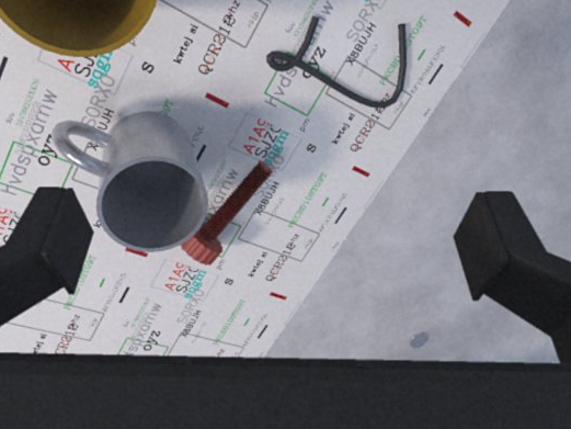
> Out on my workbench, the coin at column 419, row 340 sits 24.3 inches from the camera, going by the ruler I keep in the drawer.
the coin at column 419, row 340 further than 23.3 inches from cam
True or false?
true
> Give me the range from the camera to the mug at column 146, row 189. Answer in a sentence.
The depth at the mug at column 146, row 189 is 15.6 inches.
